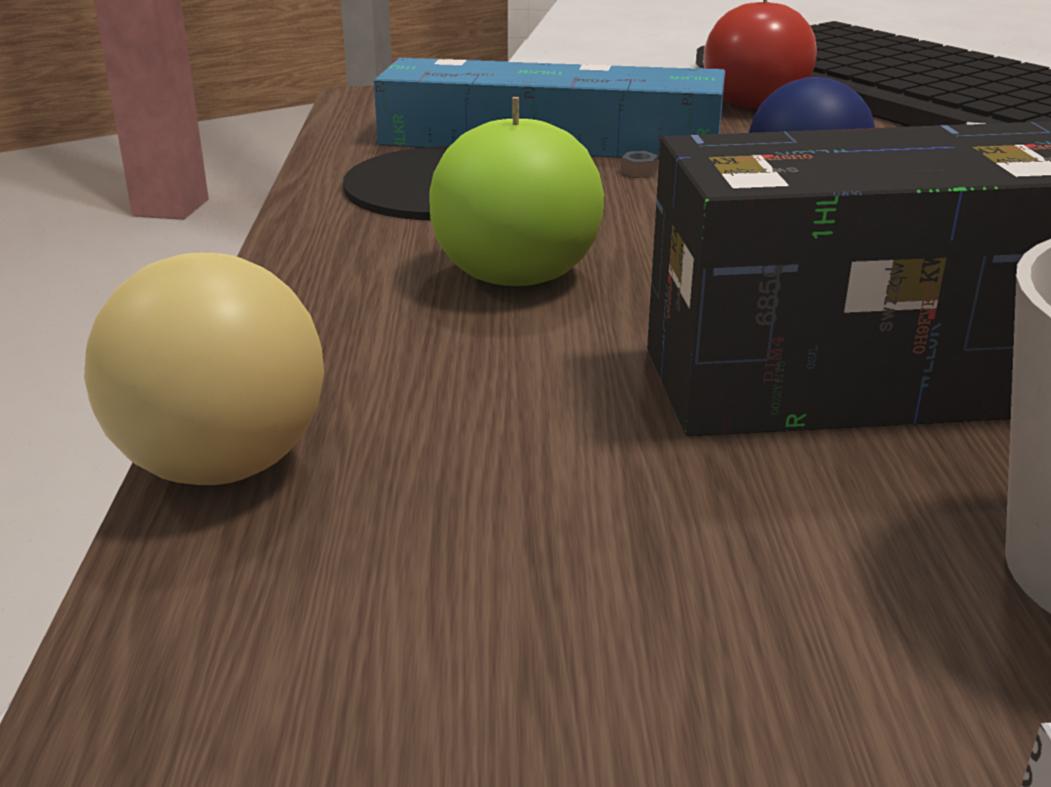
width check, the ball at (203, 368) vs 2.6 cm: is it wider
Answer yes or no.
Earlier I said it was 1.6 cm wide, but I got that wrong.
Yes
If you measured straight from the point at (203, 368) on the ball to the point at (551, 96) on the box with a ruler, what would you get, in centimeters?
About 34.4 cm
